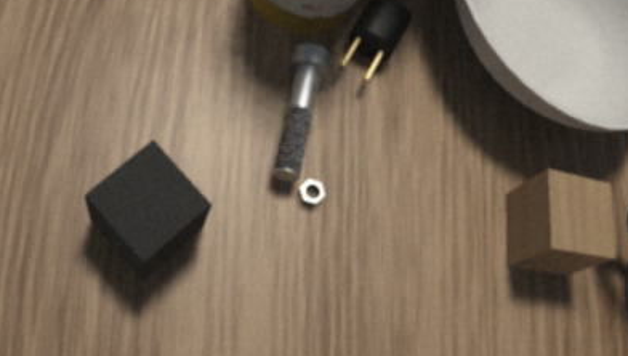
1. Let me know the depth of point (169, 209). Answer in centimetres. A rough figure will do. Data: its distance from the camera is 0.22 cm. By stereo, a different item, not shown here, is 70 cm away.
I think there's been a mix-up: it looks like 23 cm, not 0.22 cm.
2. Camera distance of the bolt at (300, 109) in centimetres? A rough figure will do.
28 cm
